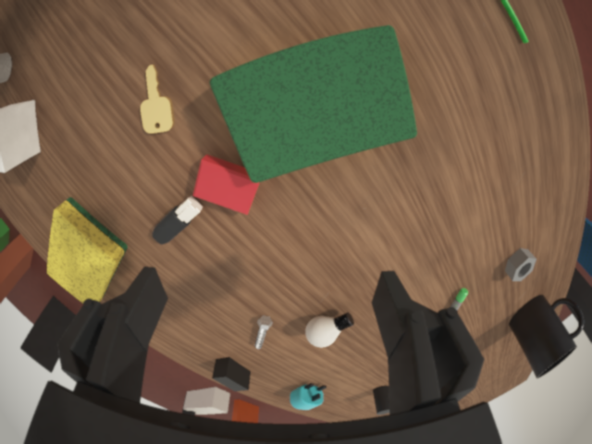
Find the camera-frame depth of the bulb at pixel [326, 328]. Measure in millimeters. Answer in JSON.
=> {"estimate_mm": 213}
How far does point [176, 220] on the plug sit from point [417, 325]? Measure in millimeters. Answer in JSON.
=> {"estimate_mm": 154}
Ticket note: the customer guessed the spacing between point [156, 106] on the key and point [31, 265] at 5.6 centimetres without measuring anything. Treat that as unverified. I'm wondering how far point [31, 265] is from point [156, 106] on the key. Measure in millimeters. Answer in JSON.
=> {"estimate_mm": 2689}
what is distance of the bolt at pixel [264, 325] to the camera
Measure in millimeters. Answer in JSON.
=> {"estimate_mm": 225}
